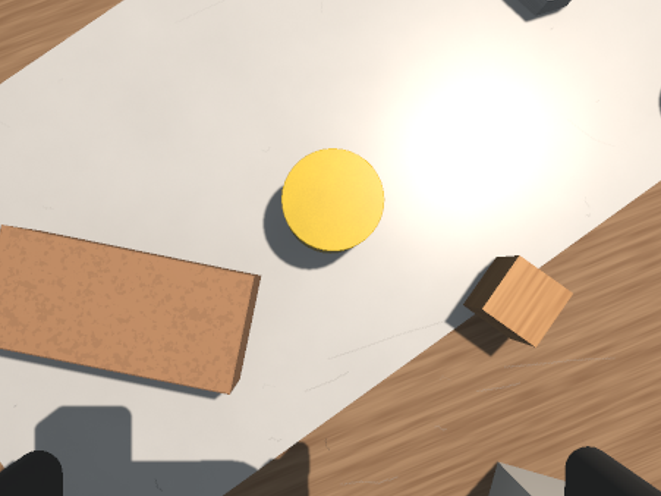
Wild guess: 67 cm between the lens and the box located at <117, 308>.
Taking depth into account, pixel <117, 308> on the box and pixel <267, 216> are 9 cm apart.
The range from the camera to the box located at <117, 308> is 24 cm.
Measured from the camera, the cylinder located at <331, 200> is 25 cm away.
